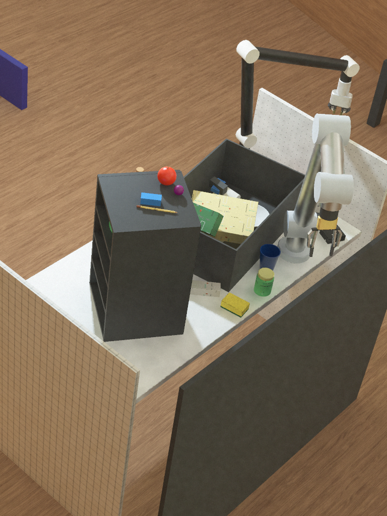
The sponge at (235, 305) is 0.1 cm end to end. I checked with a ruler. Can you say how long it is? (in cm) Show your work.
0.1 cm can't be right, so I'll go by the picture.
Depth ≈ 416.0 cm
Edges: (223, 299), (246, 311)
Size in pixels = √((246 − 223)² + (311 − 299)²) = 26 px
Focal length ≈ 1080 px
Actual size = depth × size in pixels / focal length = 416.0 × 26 / 1080 = 10.0 cm
